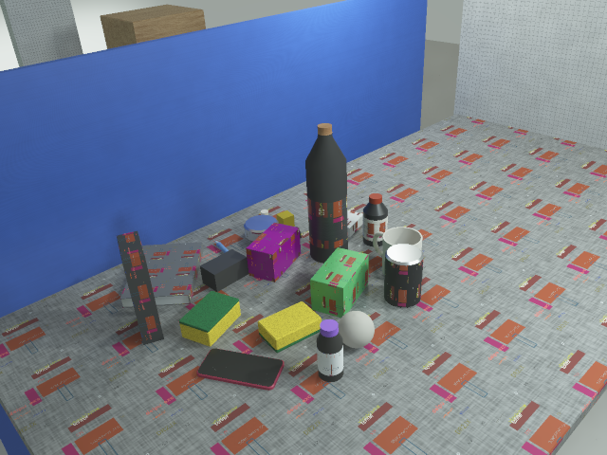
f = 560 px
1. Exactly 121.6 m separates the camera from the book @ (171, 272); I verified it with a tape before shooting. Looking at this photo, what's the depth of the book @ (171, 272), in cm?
That 121.6 m doesn't fit this picture. I'd estimate 121.6cm.
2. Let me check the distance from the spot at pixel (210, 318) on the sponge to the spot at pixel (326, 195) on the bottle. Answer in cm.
~35cm
